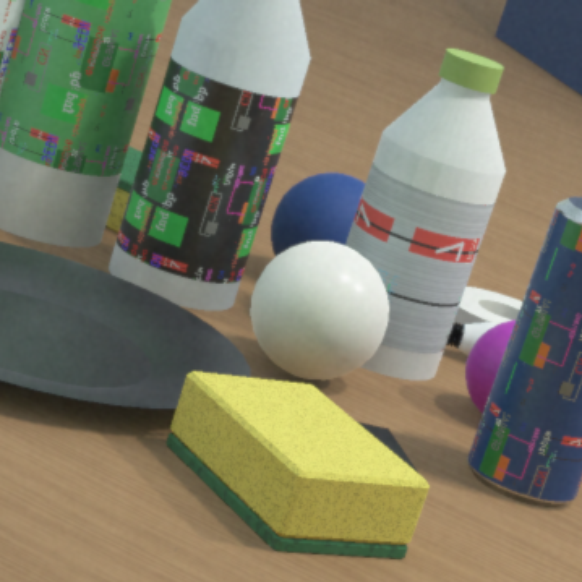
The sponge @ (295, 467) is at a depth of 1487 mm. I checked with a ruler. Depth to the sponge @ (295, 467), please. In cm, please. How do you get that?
Depth ≈ 148.7 cm (from the question)
There's nothing to calculate: the depth is 148.7 cm.
